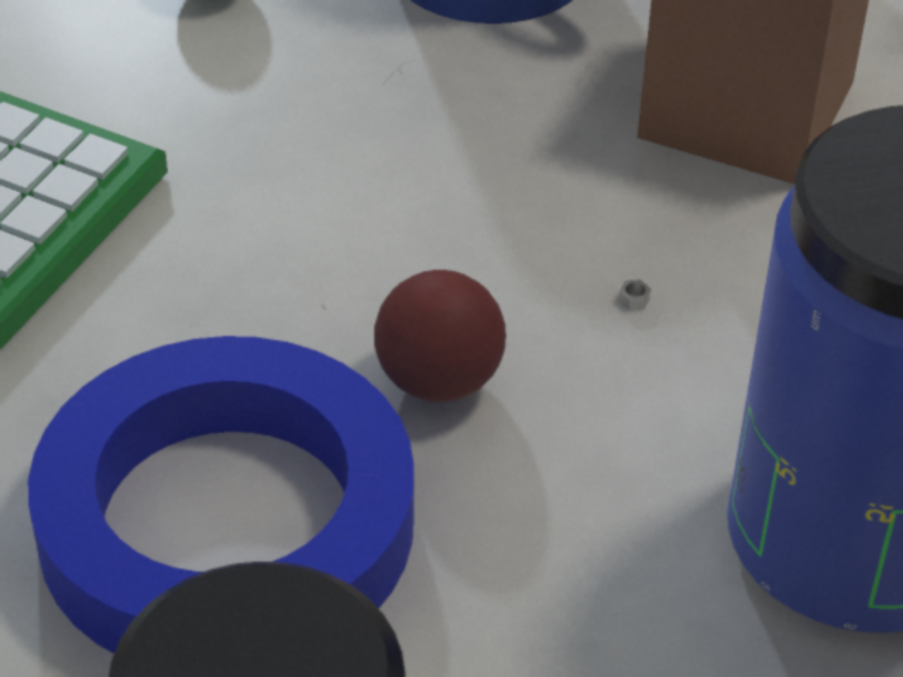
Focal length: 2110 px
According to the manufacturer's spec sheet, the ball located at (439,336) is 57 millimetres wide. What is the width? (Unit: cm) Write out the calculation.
Real size = 5.7 cm (from the question)
Answer: 5.7 cm
